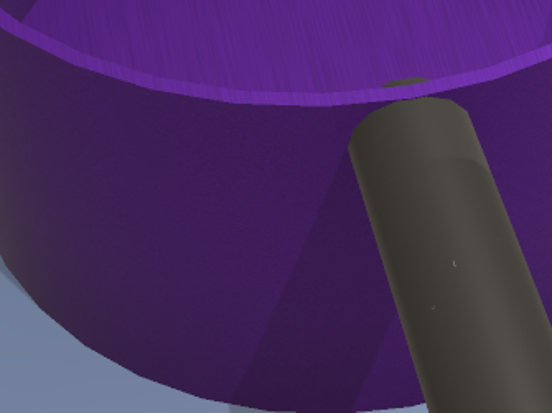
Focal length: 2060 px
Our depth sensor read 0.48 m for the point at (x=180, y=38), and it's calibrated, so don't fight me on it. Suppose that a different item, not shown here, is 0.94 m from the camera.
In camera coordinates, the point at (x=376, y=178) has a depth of 0.33 m.
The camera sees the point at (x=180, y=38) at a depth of 0.48 m.
